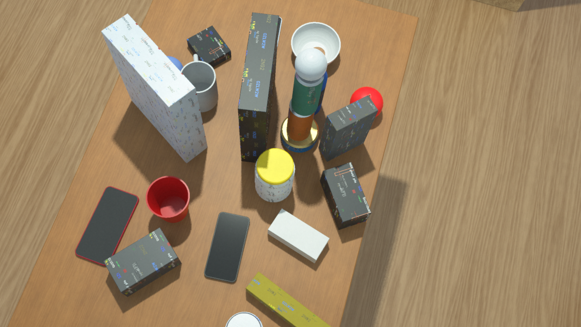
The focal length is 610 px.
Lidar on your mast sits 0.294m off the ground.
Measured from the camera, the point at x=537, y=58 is 2.462m away.
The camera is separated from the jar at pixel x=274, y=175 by 1.195m.
